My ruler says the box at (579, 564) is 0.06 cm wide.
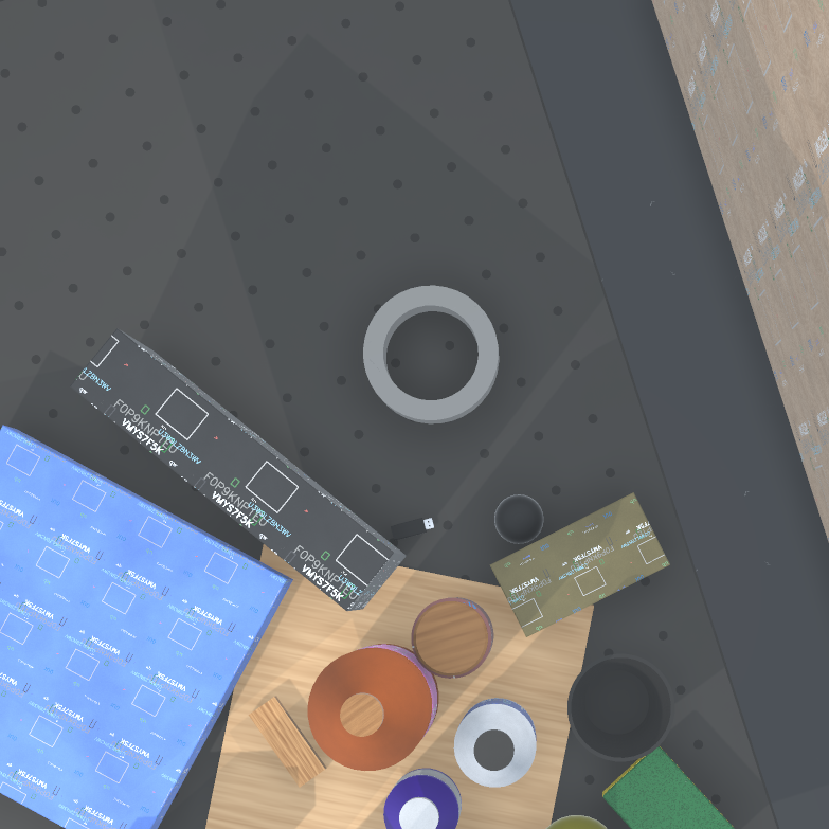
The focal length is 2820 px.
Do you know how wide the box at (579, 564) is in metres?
I think there's been a mix-up: it looks like 0.06 meters, not 0.06 cm.
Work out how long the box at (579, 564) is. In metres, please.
0.13 meters
